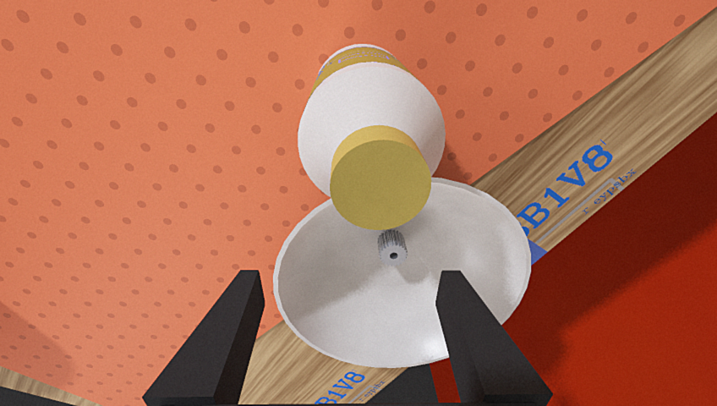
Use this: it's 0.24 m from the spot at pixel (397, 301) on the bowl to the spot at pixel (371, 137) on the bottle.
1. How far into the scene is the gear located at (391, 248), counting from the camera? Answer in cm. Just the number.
26
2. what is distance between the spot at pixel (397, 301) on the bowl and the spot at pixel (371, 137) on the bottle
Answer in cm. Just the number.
24
